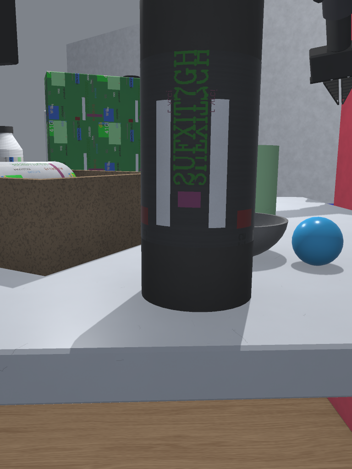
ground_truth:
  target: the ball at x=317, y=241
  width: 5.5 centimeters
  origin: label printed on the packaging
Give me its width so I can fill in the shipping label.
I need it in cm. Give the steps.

Actual size ≈ 5.5 cm, as given
No estimate is needed, so the answer is 5.5 cm.
